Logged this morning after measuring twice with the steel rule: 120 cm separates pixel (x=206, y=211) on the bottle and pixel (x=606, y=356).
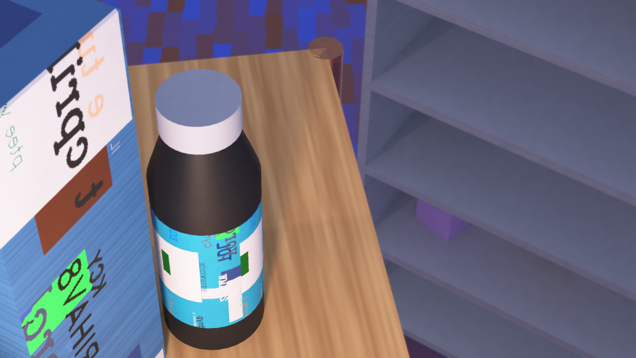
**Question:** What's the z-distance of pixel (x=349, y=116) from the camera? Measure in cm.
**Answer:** 198.8 cm

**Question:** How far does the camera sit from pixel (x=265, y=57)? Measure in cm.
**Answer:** 50 cm

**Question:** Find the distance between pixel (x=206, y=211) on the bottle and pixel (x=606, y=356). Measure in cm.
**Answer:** 120 cm

